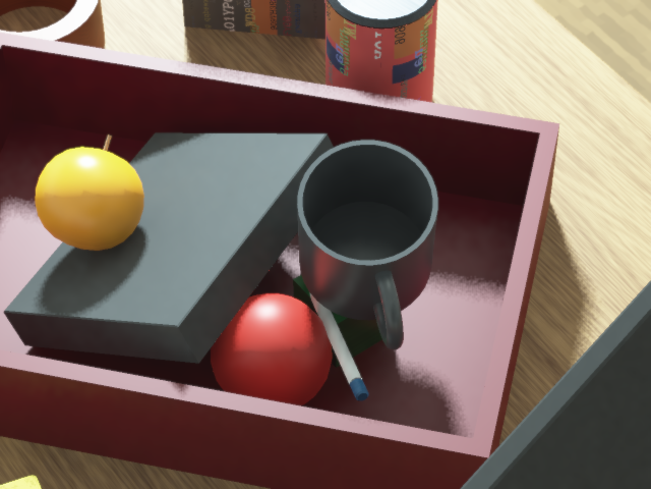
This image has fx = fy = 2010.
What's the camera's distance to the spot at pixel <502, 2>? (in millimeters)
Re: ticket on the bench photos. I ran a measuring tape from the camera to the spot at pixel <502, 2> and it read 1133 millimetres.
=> 1133 millimetres
